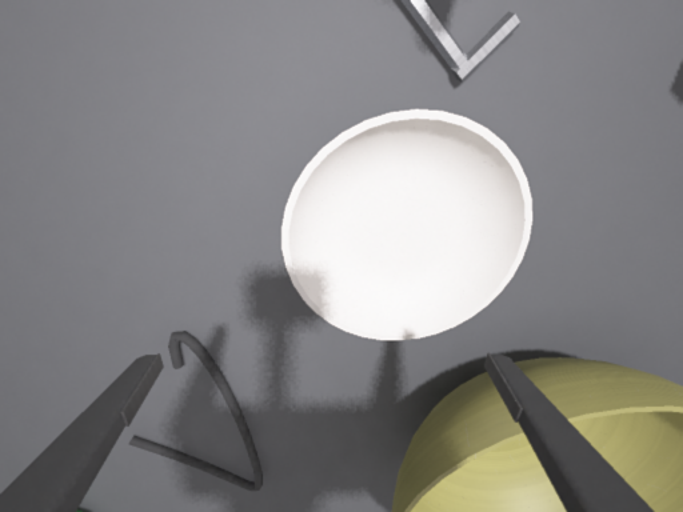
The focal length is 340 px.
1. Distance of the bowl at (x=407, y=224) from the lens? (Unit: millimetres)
about 171 millimeters
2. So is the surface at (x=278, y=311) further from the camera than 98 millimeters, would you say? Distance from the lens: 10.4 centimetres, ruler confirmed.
yes
